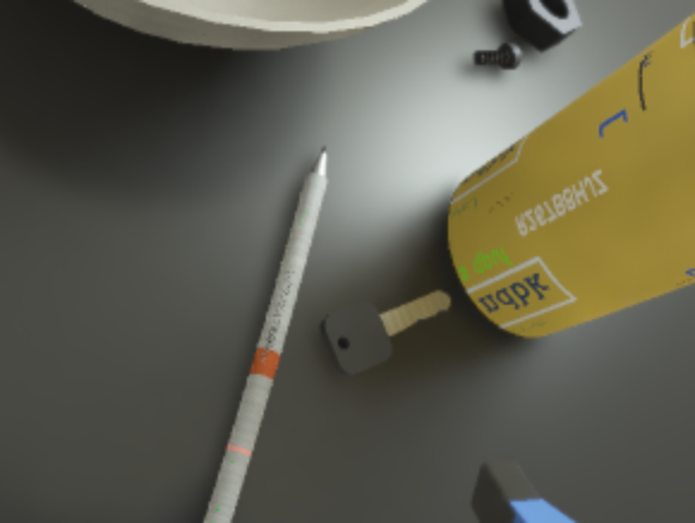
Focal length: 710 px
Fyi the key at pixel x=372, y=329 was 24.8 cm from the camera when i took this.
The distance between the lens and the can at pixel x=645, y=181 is 19.3 cm.
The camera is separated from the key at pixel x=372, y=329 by 24.8 cm.
